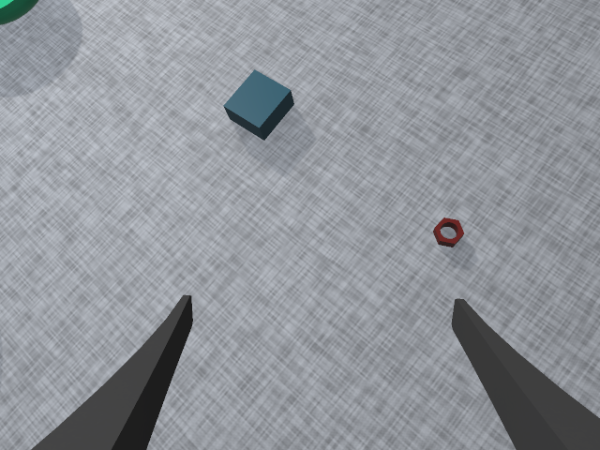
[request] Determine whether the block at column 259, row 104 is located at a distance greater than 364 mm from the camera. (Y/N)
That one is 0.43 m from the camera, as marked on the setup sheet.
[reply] Y
